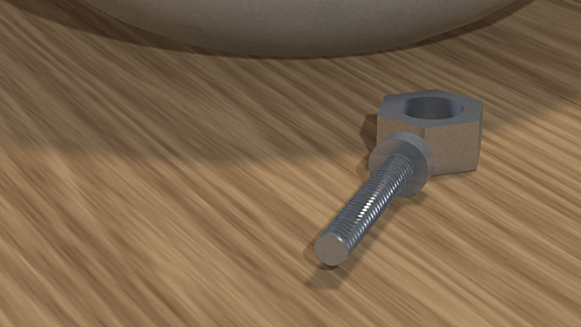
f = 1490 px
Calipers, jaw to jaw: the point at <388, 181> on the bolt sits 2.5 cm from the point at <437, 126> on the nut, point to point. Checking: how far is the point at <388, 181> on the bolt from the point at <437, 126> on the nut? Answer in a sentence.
Measured in 3D, the distance from the point at <388, 181> on the bolt to the point at <437, 126> on the nut is 2.5 cm.

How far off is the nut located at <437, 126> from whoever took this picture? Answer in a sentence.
Measured from the camera, the nut located at <437, 126> is 29.7 cm away.

